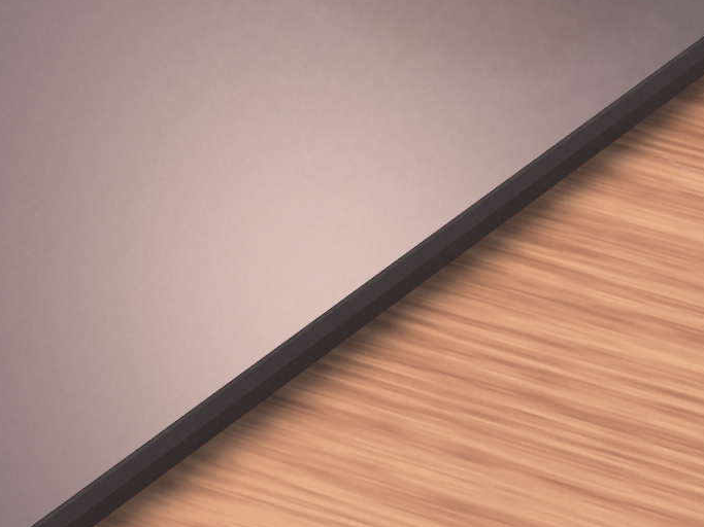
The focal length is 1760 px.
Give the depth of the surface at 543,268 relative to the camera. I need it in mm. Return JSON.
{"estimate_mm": 241}

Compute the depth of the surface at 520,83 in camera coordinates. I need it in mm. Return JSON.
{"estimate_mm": 246}

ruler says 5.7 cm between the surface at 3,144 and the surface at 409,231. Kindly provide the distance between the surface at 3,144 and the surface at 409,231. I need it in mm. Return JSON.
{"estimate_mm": 57}

